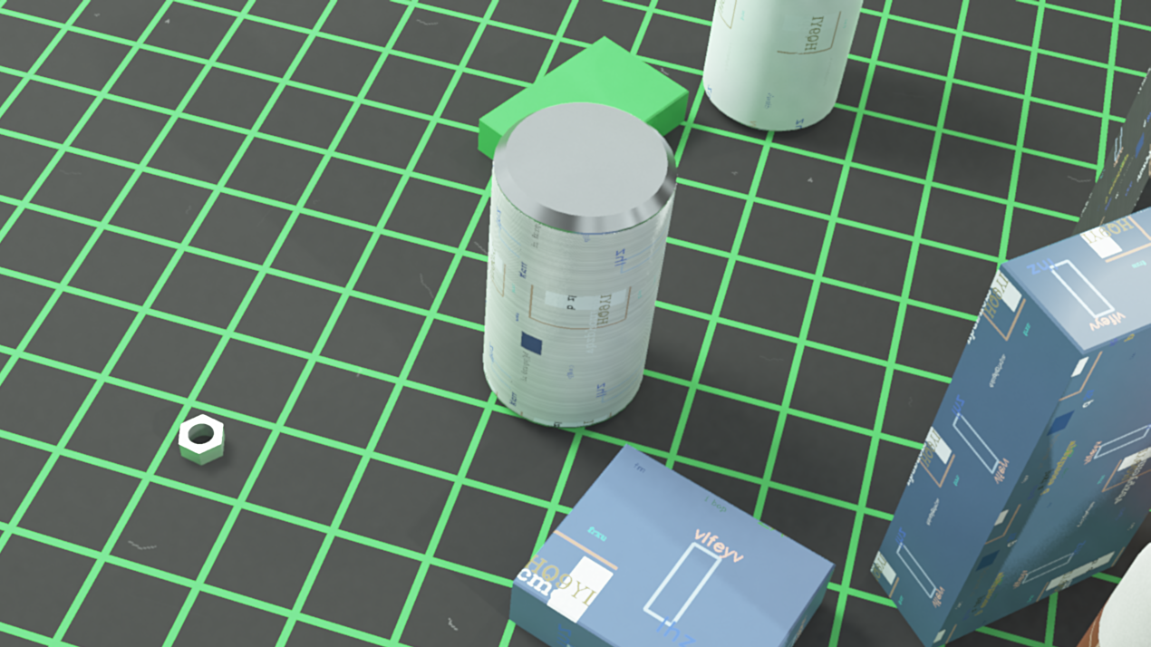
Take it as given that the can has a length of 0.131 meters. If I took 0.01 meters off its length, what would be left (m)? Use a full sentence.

That comes to 0.121 meters.

